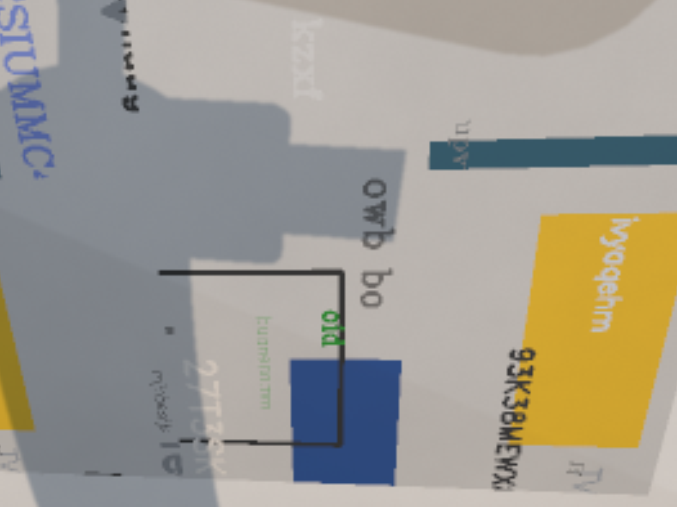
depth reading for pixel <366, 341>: 251 mm.
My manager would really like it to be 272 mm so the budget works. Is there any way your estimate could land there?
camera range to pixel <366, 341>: 251 mm.
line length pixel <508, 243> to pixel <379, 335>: 43 mm.
